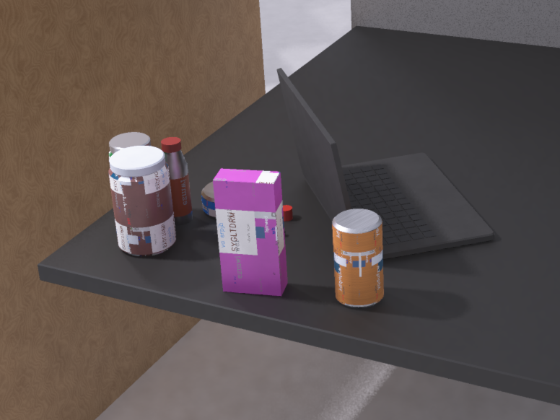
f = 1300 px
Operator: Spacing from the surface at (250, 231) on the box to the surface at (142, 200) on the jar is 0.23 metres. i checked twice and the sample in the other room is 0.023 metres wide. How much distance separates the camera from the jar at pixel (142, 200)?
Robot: 2.14 metres
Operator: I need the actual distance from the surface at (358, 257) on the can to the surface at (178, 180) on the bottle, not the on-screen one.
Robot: 0.43 metres
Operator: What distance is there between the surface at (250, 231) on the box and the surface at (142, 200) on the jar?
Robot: 0.23 metres
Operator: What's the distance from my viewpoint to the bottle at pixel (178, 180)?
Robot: 2.25 metres
